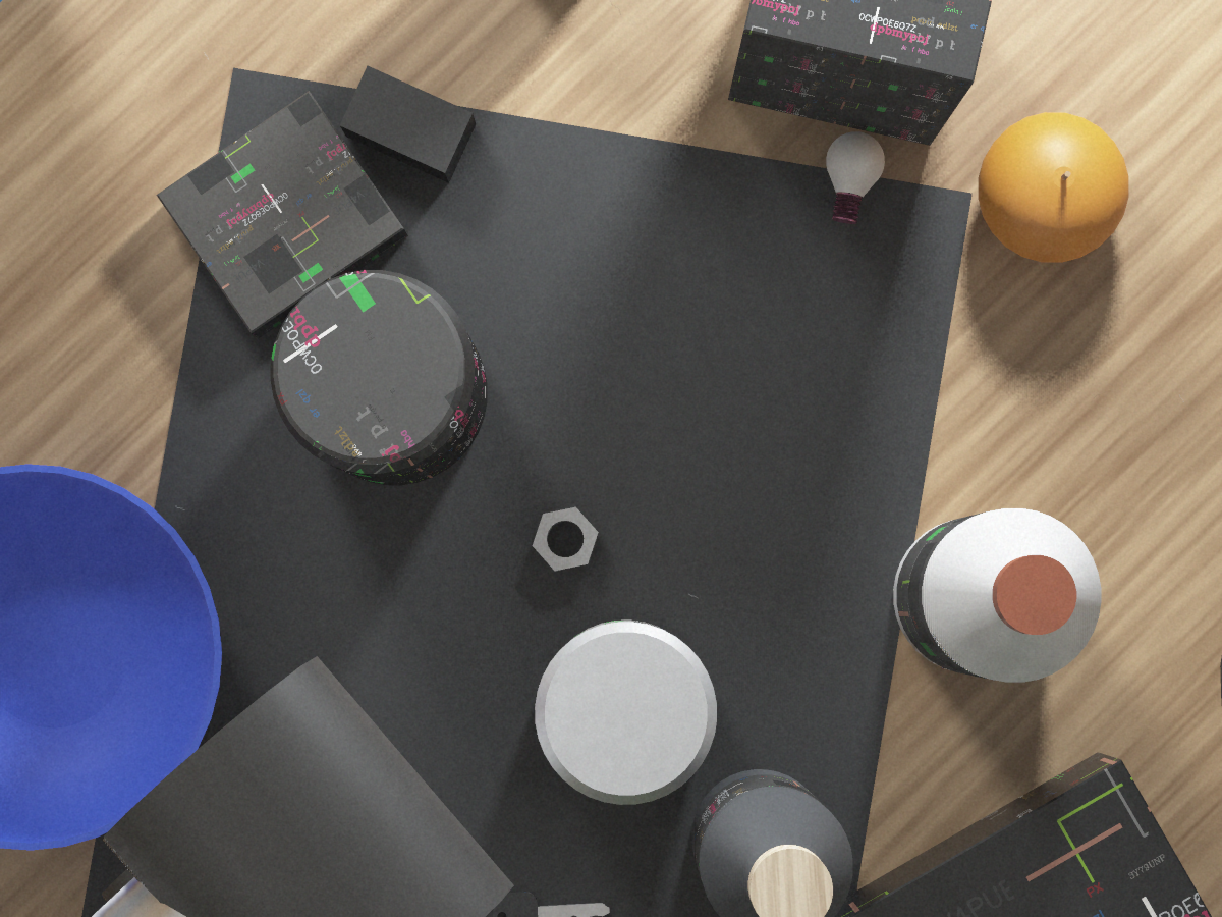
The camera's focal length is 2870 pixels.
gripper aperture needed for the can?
73 mm
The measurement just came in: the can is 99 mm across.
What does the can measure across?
99 mm
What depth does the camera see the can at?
1576 mm
